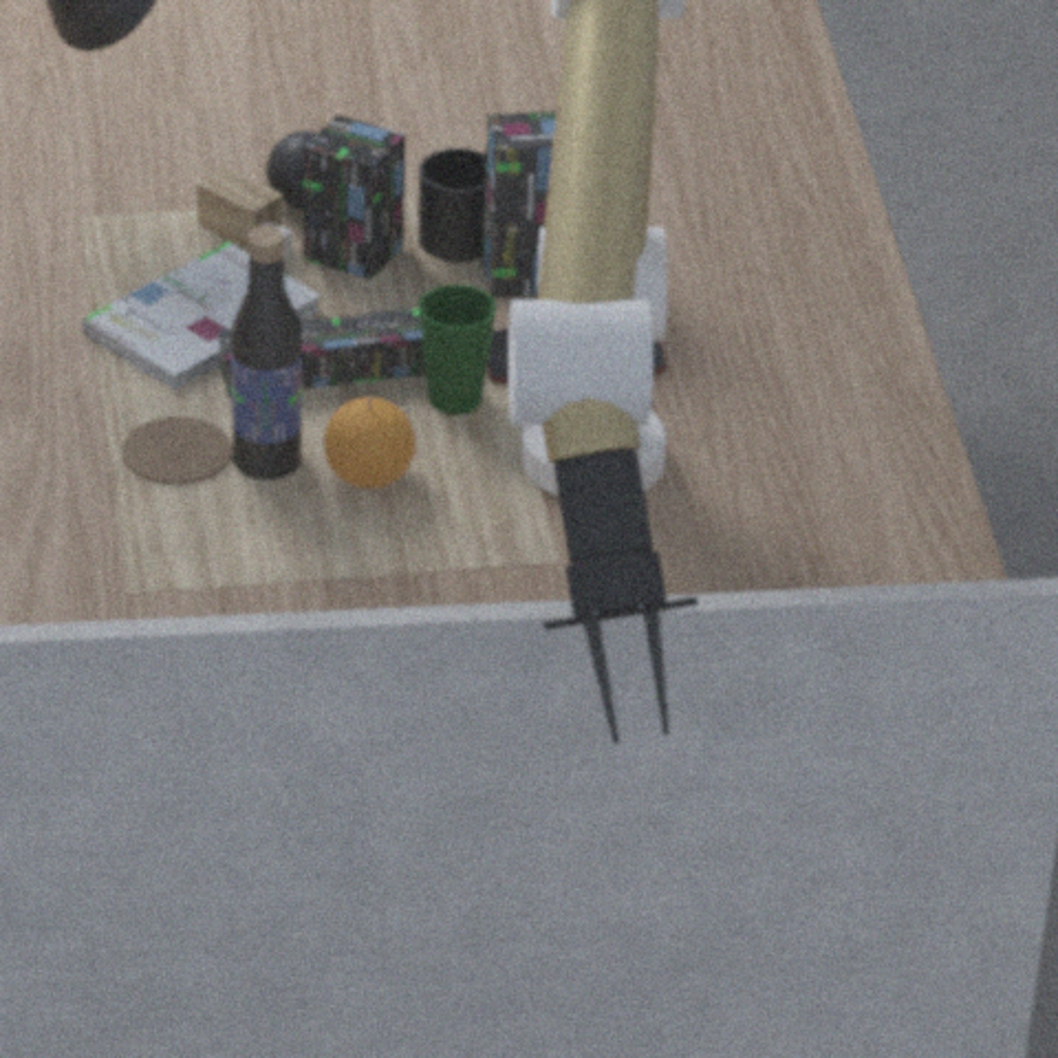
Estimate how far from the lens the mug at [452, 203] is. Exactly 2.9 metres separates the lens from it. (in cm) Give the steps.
Depth ≈ 290.0 cm (given)
No estimate is needed, so the answer is 290.0 cm.
